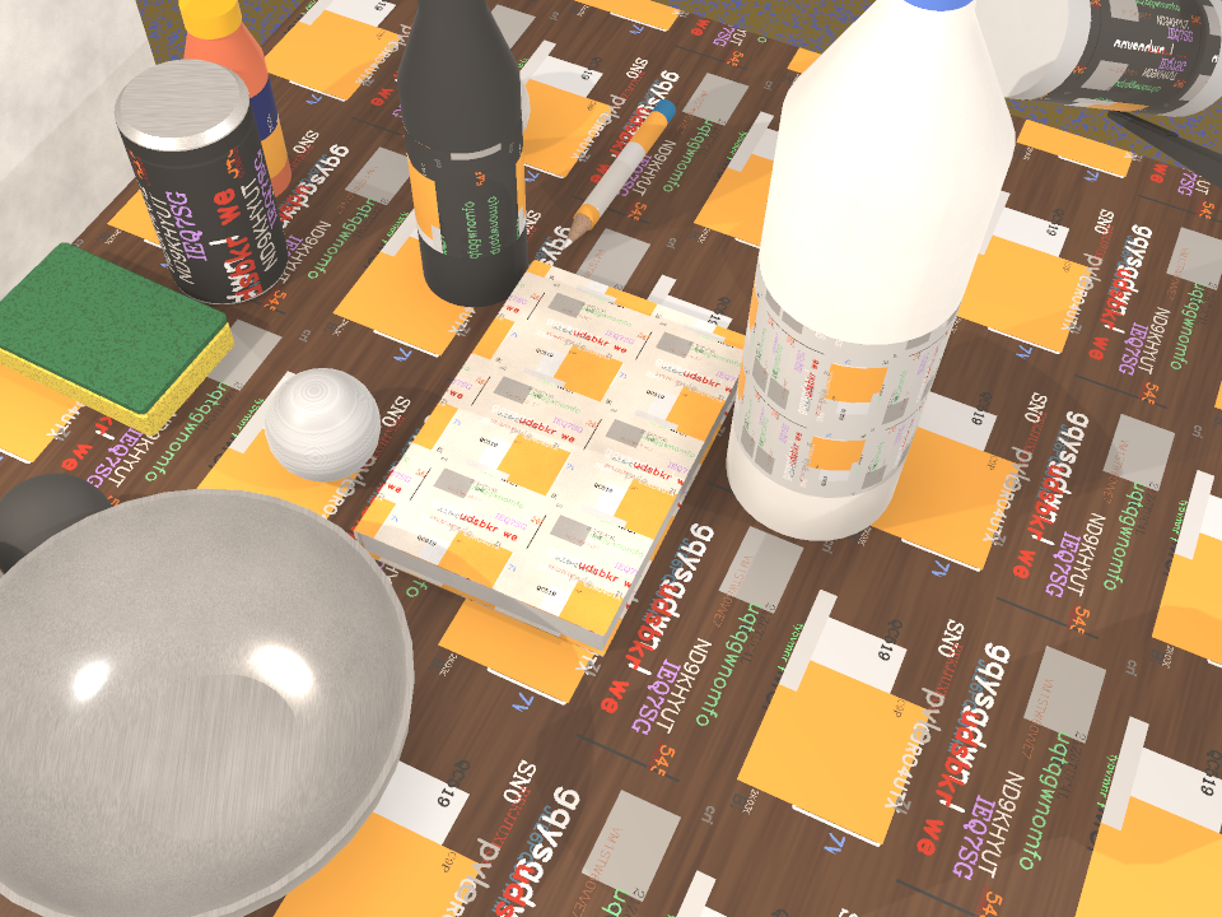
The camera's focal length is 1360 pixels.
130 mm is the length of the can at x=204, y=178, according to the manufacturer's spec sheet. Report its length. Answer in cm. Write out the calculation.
Actual size ≈ 13.0 cm (your figure)
No estimate is needed, so the answer is 13.0 cm.
